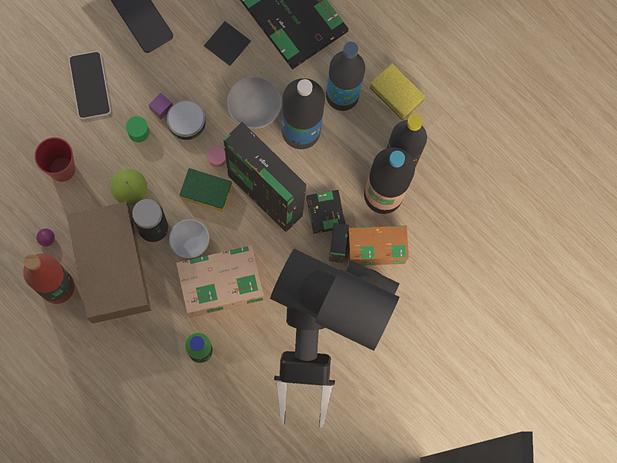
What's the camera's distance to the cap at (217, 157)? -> About 2.78 meters
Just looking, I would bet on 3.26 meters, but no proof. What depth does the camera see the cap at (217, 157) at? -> About 2.78 meters
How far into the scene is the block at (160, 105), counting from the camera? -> About 2.79 meters
